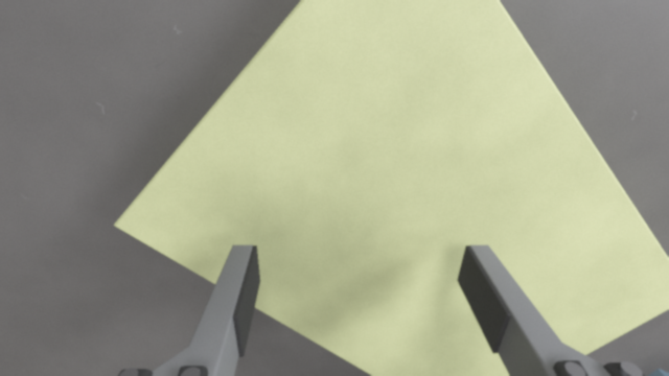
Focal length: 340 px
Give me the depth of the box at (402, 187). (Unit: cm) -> 14.3 cm
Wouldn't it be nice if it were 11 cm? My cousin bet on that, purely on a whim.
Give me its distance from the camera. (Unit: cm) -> 14.3 cm
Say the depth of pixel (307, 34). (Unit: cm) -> 11.3 cm
